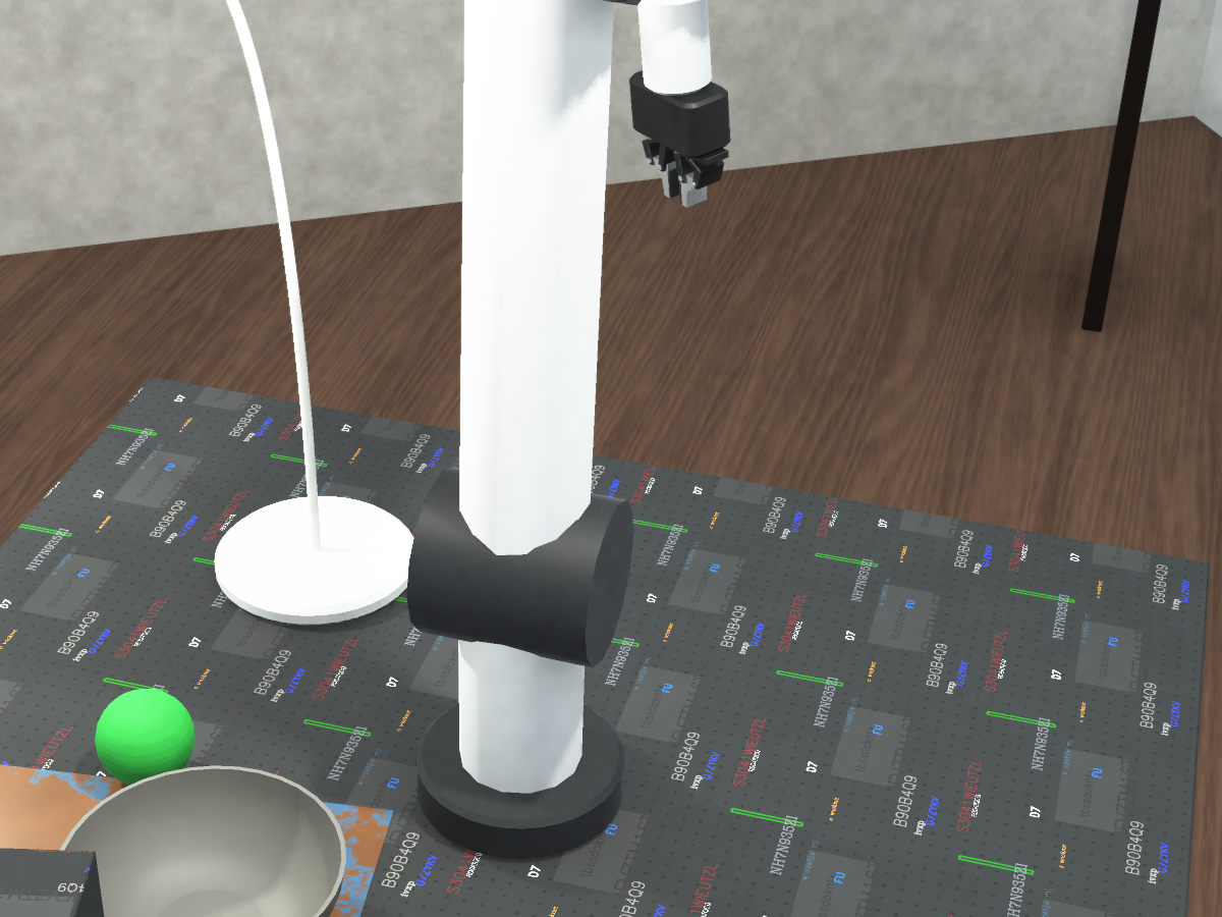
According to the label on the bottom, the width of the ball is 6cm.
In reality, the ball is 6cm wide.
